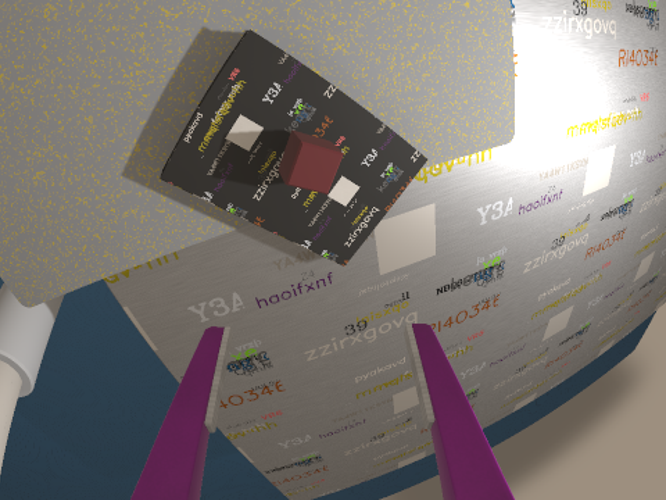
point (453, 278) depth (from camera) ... 43 centimeters
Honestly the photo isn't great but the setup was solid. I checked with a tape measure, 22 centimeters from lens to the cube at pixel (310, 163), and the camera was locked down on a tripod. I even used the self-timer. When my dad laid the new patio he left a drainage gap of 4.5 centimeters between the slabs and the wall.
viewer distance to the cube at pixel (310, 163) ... 22 centimeters
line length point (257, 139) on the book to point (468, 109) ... 17.8 centimeters
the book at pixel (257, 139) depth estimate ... 23 centimeters
